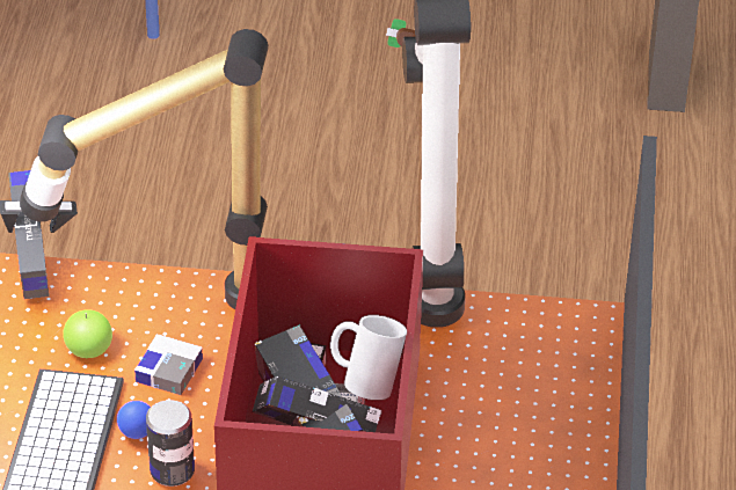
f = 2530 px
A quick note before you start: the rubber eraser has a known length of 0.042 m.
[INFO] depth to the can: 3.63 m
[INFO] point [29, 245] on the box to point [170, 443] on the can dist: 0.46 m
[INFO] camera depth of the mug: 3.6 m
